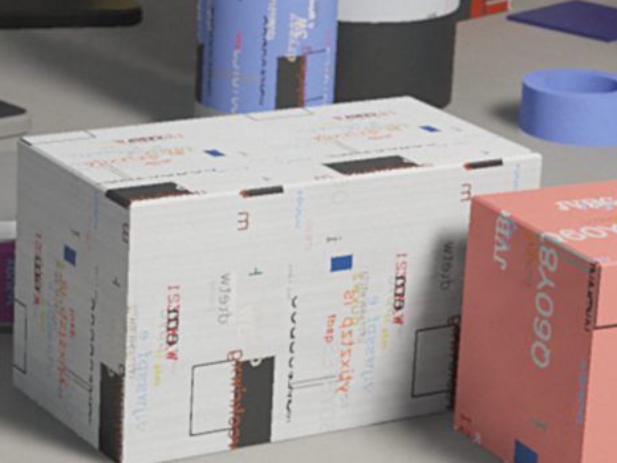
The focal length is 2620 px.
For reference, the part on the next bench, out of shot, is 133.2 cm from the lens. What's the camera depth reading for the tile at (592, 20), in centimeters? 122.1 centimeters
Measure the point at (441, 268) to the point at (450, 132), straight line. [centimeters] 4.6 centimeters
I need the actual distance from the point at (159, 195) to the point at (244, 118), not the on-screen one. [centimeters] 8.3 centimeters
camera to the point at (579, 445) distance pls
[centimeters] 66.9 centimeters
